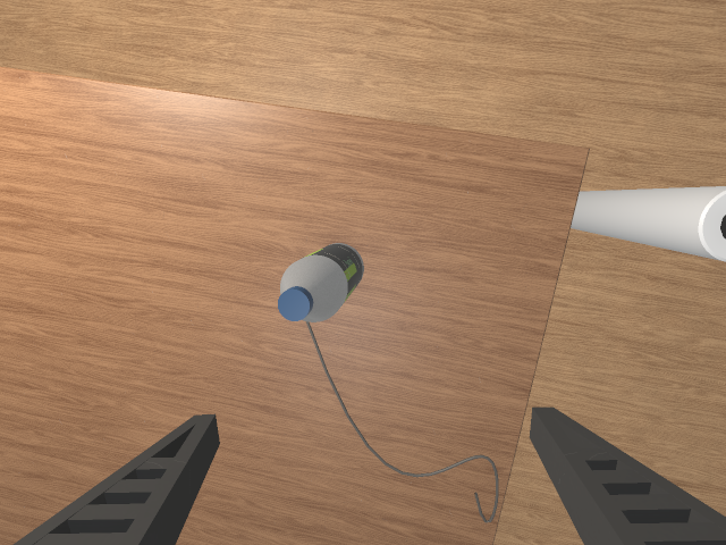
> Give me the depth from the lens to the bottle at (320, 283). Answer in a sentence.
The z-distance from the camera to the bottle at (320, 283) is 16.8 inches.
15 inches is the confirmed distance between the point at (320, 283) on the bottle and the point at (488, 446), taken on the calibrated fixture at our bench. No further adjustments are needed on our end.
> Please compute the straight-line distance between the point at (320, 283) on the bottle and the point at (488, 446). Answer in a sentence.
Between the point at (320, 283) on the bottle and the point at (488, 446), the distance is 15 inches.
